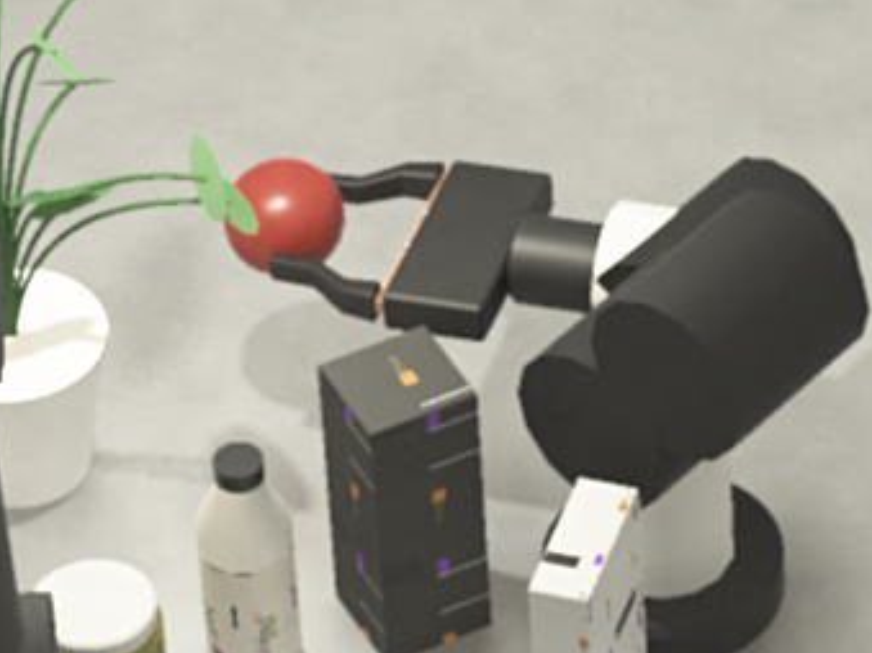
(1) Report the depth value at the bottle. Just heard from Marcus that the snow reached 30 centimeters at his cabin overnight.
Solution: 501 centimeters.
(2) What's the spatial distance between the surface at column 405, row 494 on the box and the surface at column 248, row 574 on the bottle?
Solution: roughly 10 centimeters
